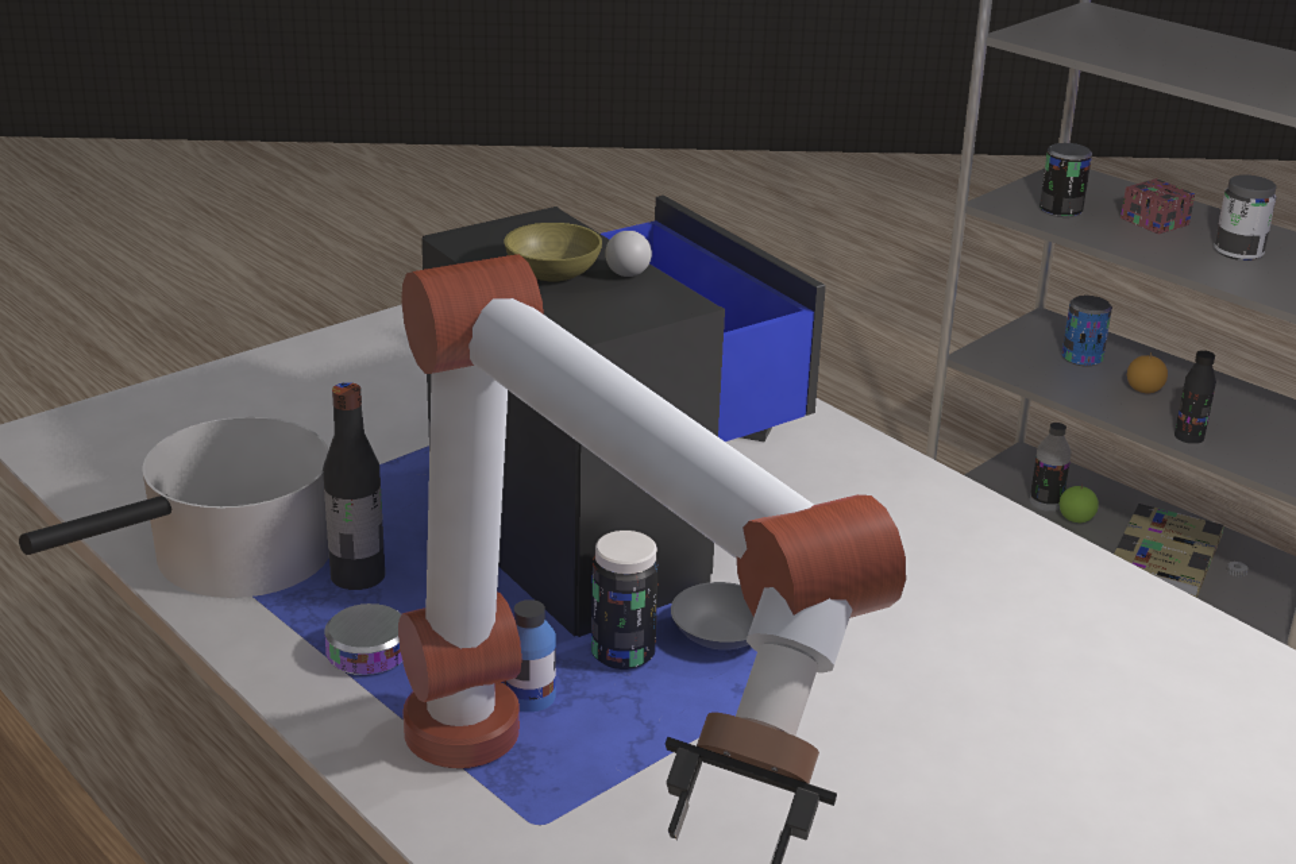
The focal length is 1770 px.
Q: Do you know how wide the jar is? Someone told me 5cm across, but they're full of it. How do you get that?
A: Distance from the camera ≈ 177.6 cm
Endpoints: (591, 598), (656, 601)
Apparent size = √((656 - 591)² + (601 - 598)²) = 65 px
Real size = distance from the camera × apparent size / focal length = 177.6 × 65 / 1770 = 6.5 cm
